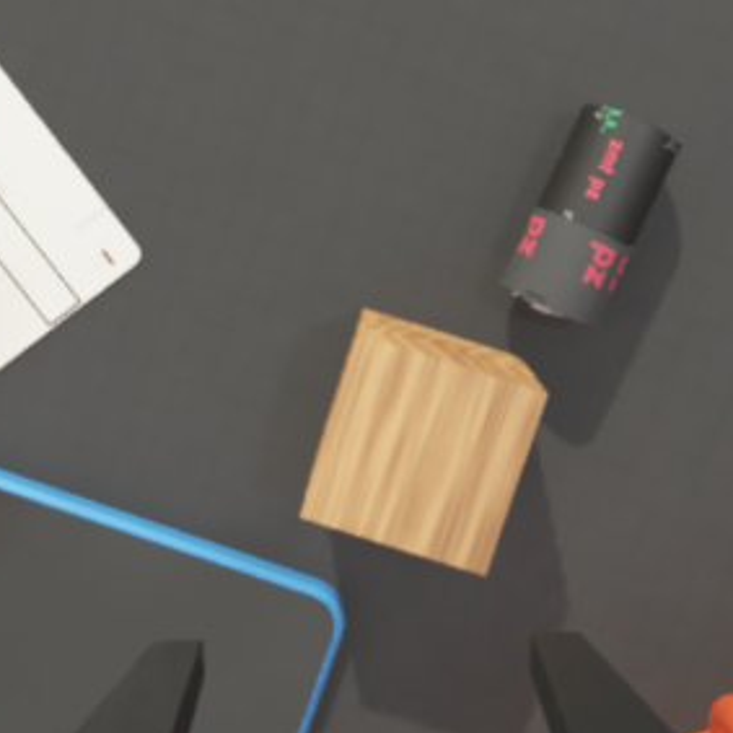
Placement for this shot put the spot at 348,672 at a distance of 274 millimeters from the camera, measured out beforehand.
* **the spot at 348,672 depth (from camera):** 274 millimeters
